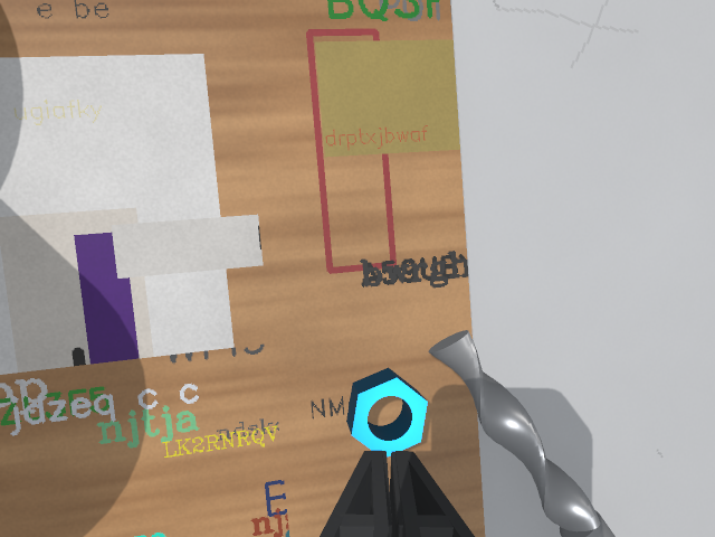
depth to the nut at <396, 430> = 10.6 cm
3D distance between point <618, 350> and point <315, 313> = 8.2 cm
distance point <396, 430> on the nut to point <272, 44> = 9.1 cm
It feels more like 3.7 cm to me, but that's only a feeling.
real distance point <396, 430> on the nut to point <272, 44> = 9.1 cm
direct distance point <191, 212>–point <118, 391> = 4.2 cm
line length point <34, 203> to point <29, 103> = 2 cm
